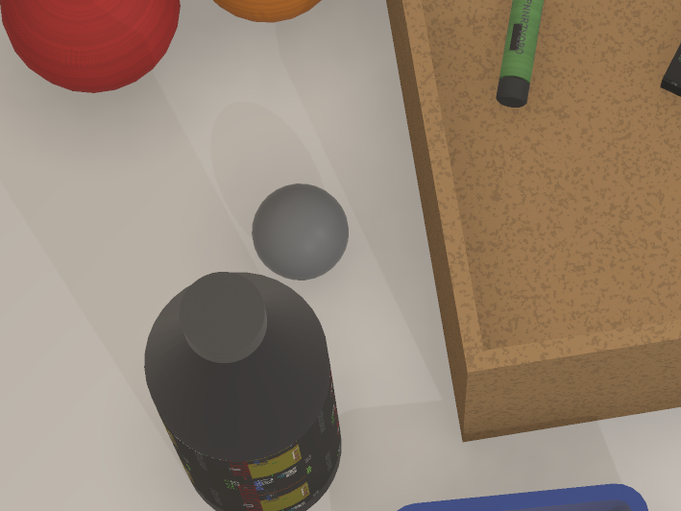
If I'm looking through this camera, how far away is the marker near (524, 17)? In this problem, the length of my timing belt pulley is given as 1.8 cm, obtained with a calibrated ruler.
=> 103.7 cm, roughly.
